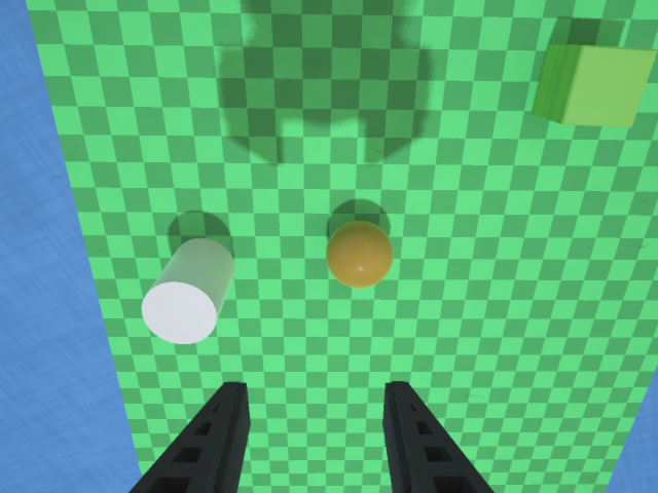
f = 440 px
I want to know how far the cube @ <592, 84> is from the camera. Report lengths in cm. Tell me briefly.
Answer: Depth: 18 cm.
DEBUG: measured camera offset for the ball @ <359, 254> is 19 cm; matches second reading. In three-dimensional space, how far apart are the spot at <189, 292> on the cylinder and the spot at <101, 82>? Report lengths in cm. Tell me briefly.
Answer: It comes to 10 cm.
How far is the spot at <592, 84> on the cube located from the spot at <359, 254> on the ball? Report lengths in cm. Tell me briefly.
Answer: I get 11 cm.
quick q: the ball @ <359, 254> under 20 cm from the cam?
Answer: yes
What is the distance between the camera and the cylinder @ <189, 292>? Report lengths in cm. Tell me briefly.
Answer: Depth: 18 cm.
